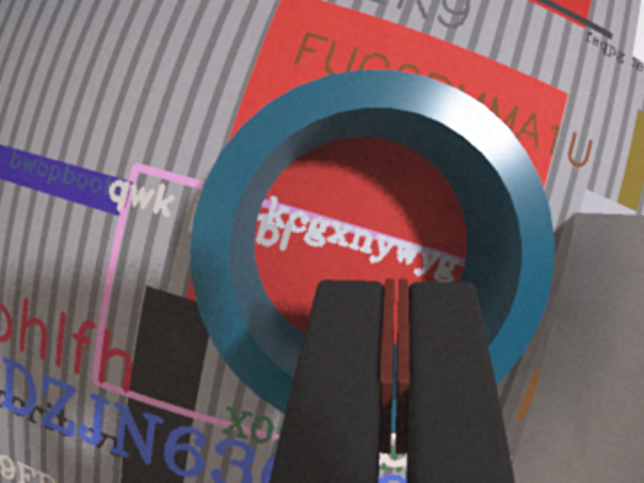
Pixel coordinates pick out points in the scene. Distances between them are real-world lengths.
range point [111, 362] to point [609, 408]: 177 mm
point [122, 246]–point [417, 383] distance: 133 mm
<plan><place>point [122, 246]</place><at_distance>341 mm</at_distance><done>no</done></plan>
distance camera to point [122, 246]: 162 mm
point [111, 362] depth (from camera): 165 mm
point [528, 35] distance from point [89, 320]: 201 mm
